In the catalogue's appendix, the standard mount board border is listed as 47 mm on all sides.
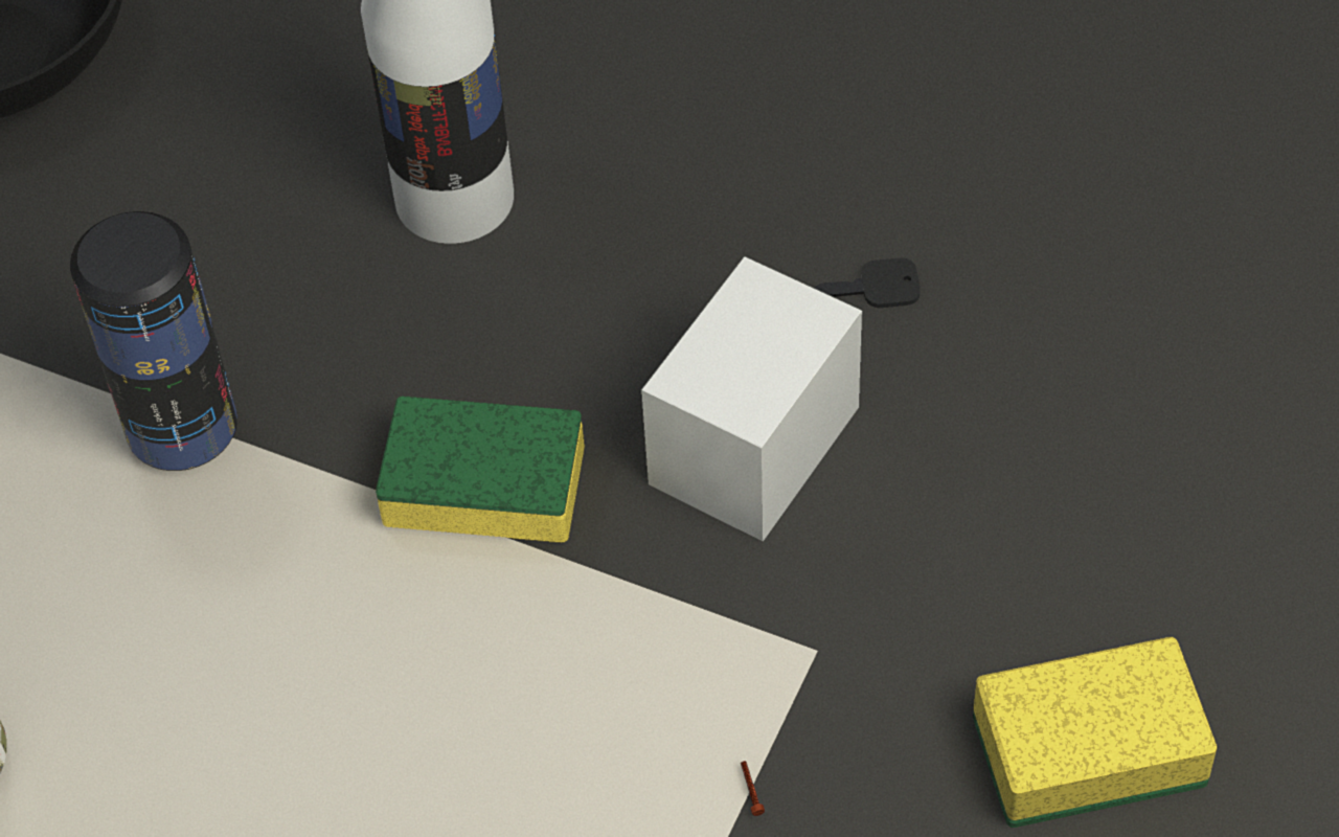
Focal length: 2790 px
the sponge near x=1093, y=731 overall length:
94 mm
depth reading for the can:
1227 mm
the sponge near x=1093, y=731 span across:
65 mm
